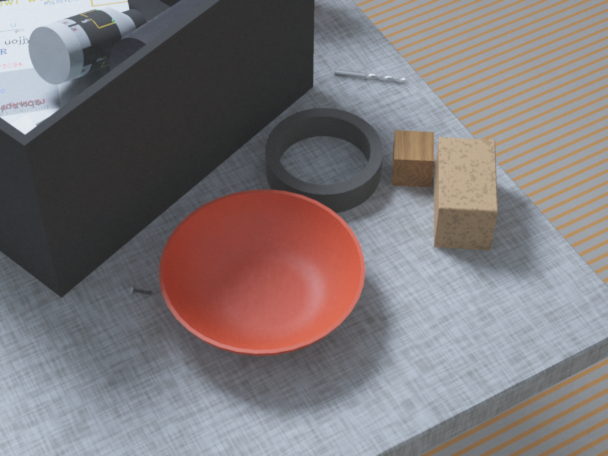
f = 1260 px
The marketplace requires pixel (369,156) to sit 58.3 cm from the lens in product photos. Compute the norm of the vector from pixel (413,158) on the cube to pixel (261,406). About 24.3 cm.
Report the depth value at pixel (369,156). About 104.1 cm.
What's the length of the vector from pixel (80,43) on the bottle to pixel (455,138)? About 31.2 cm.
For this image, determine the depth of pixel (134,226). About 99.4 cm.
